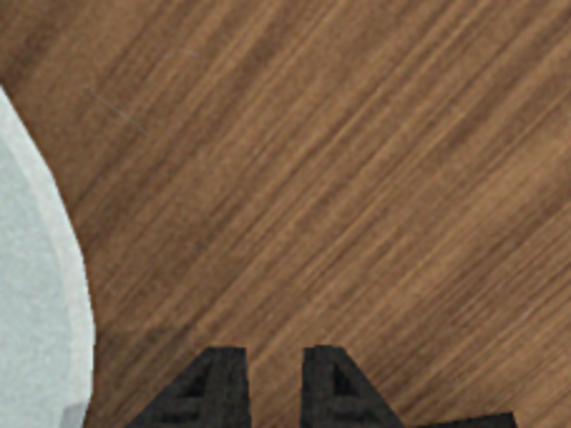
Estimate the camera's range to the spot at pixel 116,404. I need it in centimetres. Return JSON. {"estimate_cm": 14.5}
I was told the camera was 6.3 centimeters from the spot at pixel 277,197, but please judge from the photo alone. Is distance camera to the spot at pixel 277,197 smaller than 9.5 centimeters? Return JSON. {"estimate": false}
